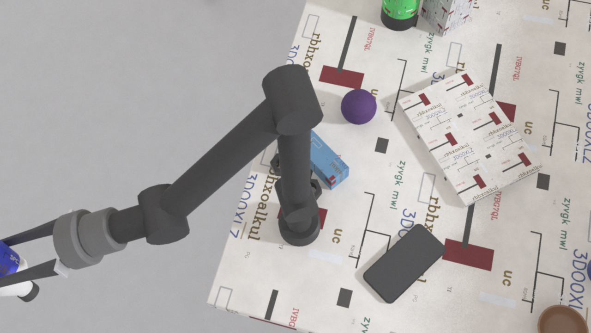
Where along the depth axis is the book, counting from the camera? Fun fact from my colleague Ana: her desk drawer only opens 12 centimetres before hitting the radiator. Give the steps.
Actual span ~ 24.6 cm
Opposite edges: (435, 83), (503, 188)
Span in the image = sqrt((503 - 435)**2 + (188 - 83)**2) = 125 px
Focal length ~ 630 px
Distance from the camera = focal length * actual span / span in the image = 630 * 24.6 / 125 = 124.0 cm
